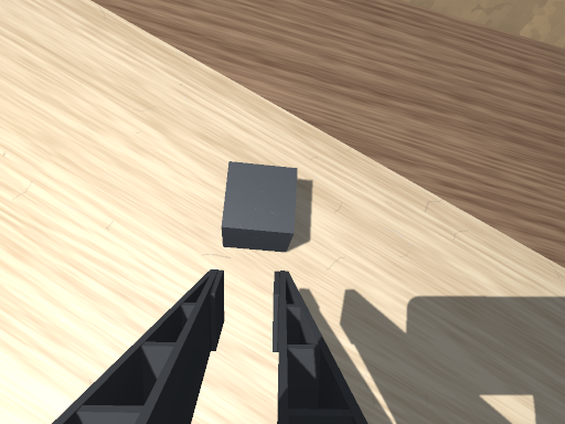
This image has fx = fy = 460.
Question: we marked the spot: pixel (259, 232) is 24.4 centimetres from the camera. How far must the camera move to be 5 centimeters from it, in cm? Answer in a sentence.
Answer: That would be 19.4 centimeters.

